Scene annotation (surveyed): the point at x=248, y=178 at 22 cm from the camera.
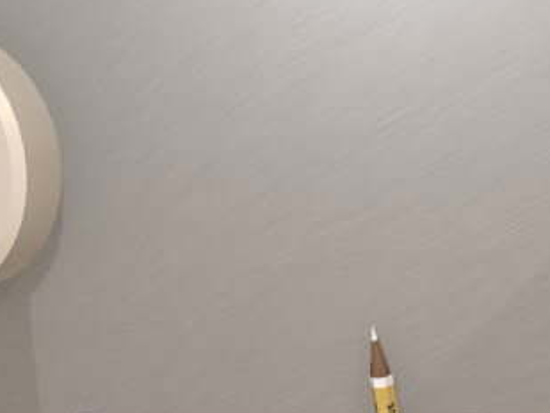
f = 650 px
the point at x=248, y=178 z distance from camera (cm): 22
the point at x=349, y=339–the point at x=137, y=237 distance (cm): 8
